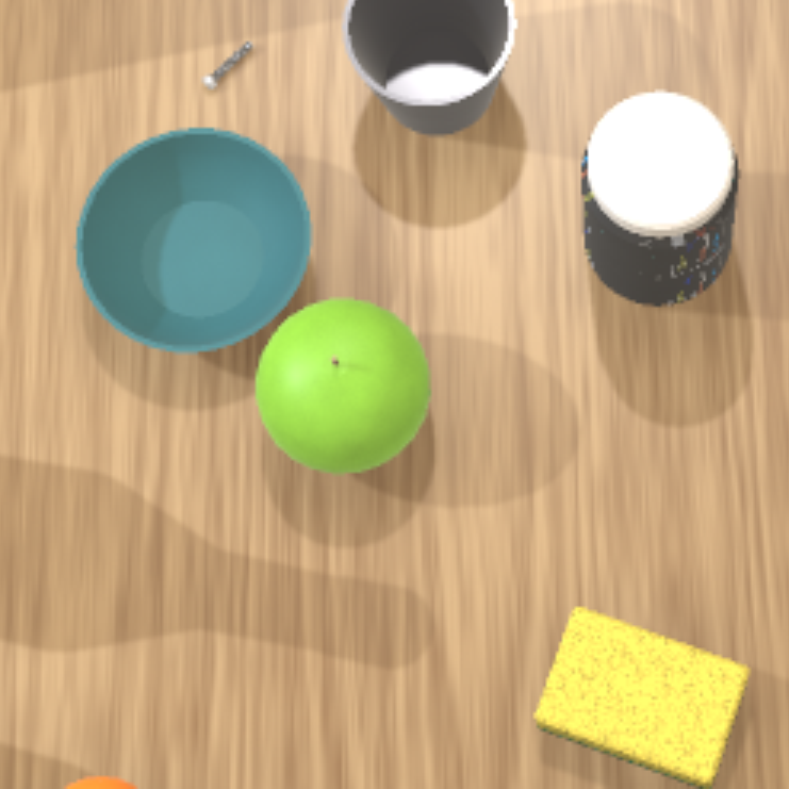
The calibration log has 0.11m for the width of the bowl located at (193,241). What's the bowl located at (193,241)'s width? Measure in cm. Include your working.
Real size ≈ 11.0 cm (given)
So the width is 11.0 cm.
